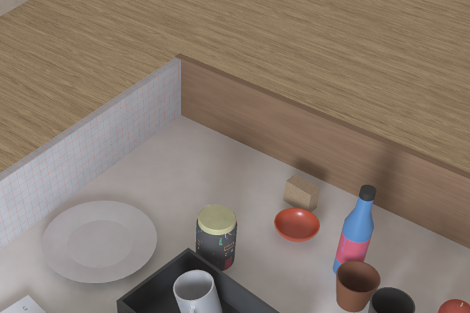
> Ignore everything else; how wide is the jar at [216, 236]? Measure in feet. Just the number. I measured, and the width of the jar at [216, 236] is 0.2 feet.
0.2
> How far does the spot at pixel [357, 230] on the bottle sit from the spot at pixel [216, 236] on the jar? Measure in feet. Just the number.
0.7
